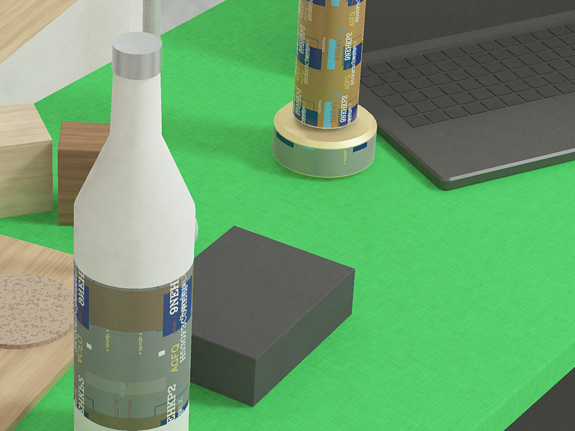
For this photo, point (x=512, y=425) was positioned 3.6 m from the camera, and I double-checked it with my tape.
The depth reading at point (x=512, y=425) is 3.6 m.
